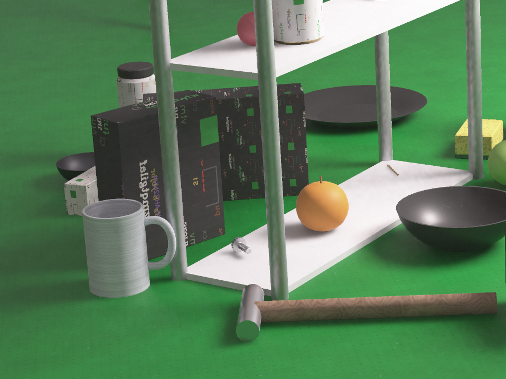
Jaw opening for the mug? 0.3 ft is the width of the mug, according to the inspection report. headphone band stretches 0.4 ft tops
0.3 ft
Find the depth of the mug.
~5.3 ft
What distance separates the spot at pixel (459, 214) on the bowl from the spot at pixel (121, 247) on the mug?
~1.3 ft
